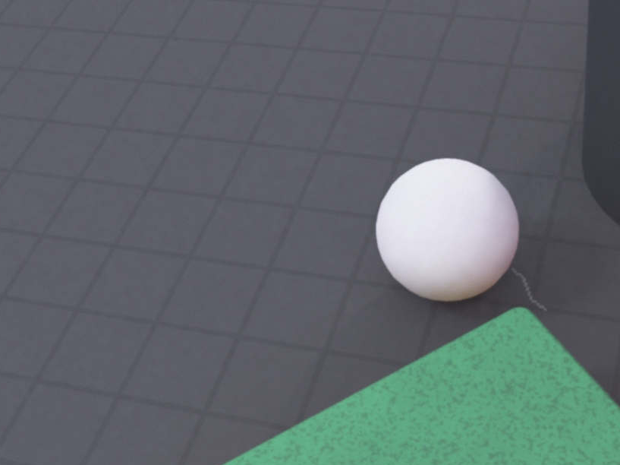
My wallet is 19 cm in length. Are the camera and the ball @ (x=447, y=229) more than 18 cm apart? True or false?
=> true
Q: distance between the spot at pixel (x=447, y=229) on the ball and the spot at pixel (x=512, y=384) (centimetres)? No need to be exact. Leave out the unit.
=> 5
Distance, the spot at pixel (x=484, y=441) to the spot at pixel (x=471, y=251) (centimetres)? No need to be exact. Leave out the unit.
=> 6
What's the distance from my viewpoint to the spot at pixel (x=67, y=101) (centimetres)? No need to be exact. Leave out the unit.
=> 40
